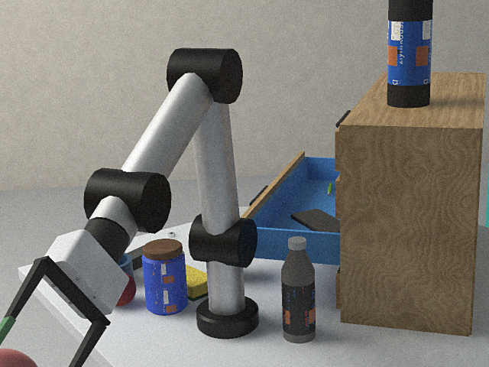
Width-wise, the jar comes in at 0.08 metres.
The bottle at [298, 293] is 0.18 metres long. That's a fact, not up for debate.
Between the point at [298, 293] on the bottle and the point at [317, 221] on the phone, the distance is 0.29 metres.
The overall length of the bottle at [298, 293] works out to 0.18 metres.
